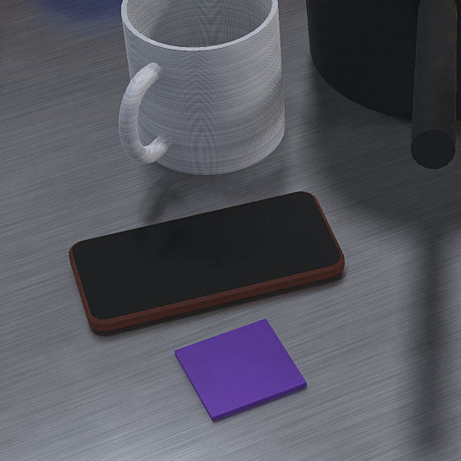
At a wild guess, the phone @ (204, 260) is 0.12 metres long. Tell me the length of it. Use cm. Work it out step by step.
Distance ~ 92.0 cm
Edge pixels: (78, 289), (331, 228)
Size in pixels = sqrt((331 - 78)**2 + (289 - 228)**2) = 260 px
Focal length ~ 1690 px
Actual size = distance * size in pixels / focal length = 92.0 * 260 / 1690 = 14.2 cm
